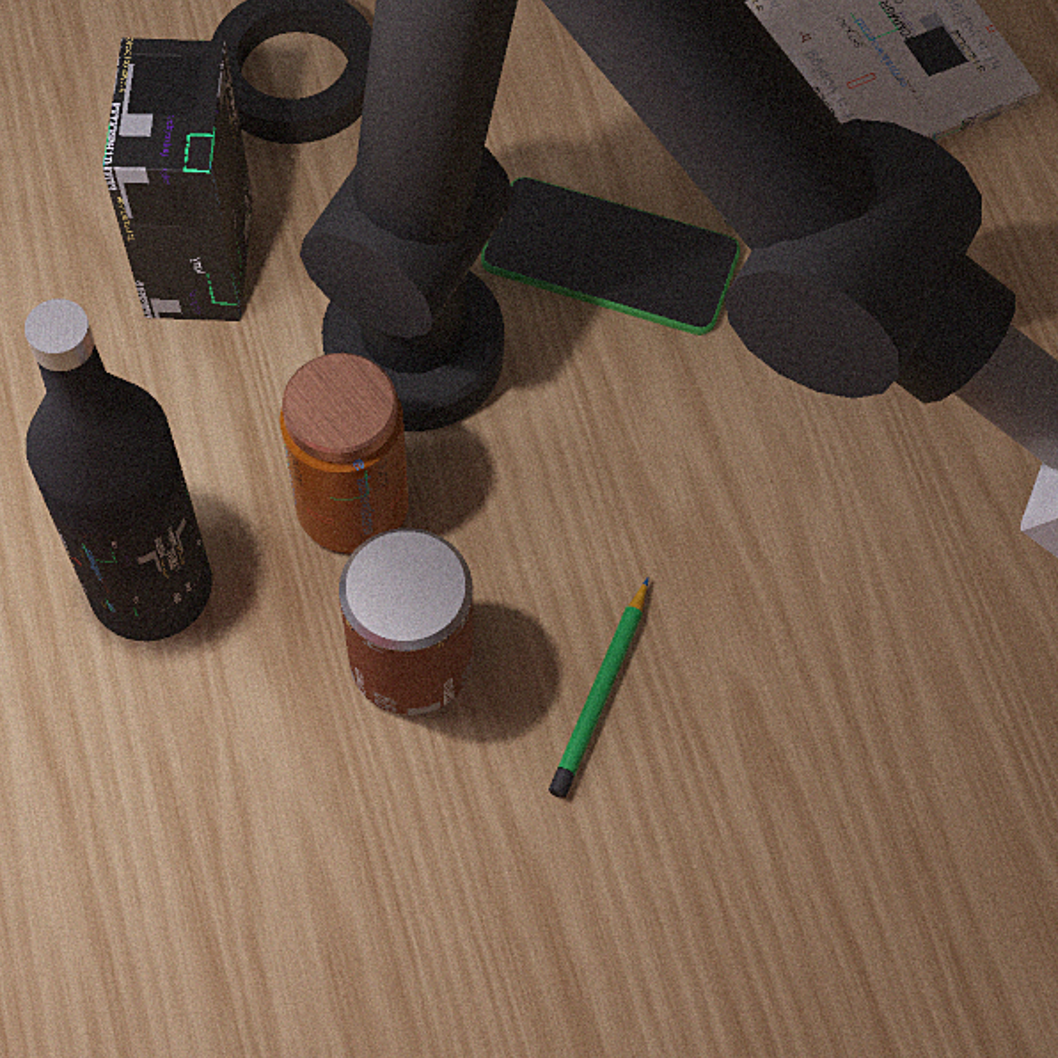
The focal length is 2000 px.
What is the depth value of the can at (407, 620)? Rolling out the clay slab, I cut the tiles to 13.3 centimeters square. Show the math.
Actual span: about 7.0 cm
Edges: (344, 623), (472, 619)
Apparent span = sqrt((472 - 344)^2 + (623 - 619)^2) = 128 px
Distance = focal length * actual span / apparent span = 2000 * 7.0 / 128 = 109.4 cm
